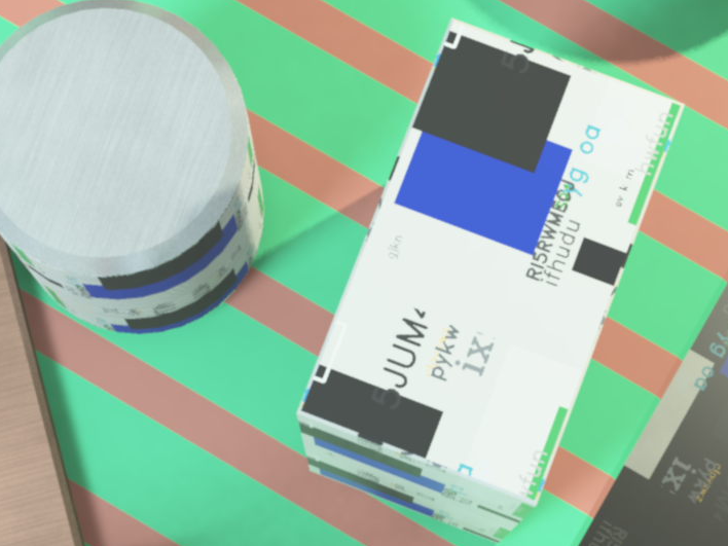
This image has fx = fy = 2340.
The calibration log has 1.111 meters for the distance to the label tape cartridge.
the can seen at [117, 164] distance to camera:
0.6 meters
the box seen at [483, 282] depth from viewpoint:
0.553 meters
